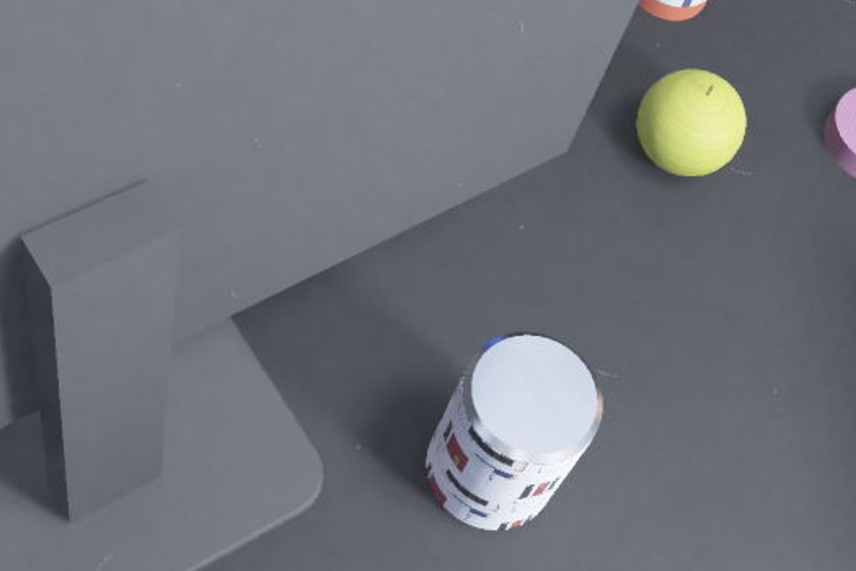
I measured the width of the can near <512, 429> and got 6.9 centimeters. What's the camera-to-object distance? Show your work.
Actual size ≈ 6.9 cm (your figure)
Opposite edges: (454, 393), (568, 469)
Size in the image = √((568 - 454)² + (469 - 393)²) = 137 px
Focal length ≈ 1500 px
Distance from the camera = focal length × actual size / size in the image = 1500 × 6.9 / 137 = 75.5 cm
